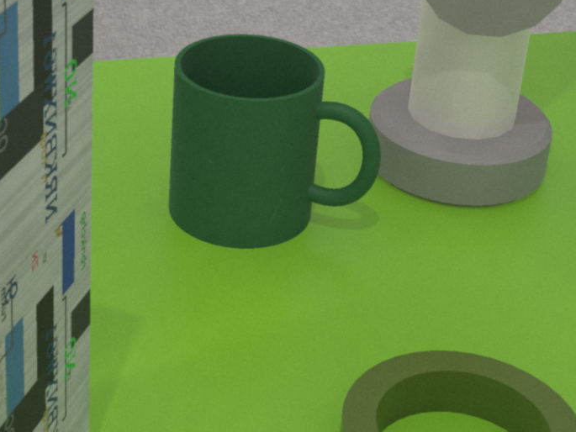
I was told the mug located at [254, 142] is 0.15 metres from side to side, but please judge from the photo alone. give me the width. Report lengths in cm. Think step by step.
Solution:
Distance from the camera: about 73.5 cm
Opposite edges: (172, 138), (379, 147)
Span in the image = sqrt((379 - 172)^2 + (147 - 138)^2) = 207 px
Focal length: about 1370 px
Real span = distance from the camera * span in the image / focal length = 73.5 * 207 / 1370 = 11.1 cm
